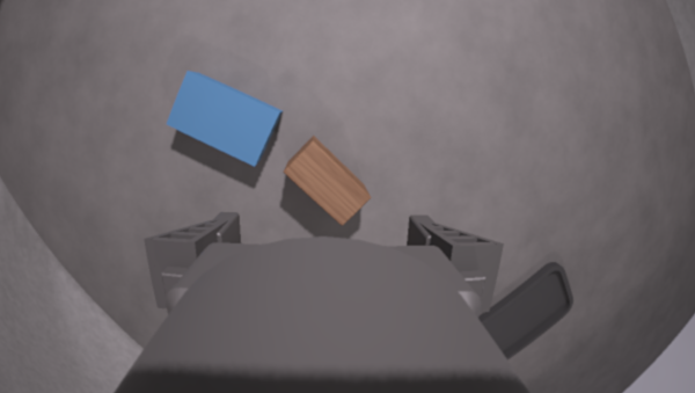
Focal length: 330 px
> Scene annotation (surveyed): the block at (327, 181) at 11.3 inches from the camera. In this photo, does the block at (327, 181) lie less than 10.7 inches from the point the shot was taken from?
No.
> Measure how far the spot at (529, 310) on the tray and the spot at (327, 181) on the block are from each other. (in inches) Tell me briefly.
It comes to 14.3 inches.
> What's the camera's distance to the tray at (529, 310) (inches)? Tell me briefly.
16.4 inches from the camera.
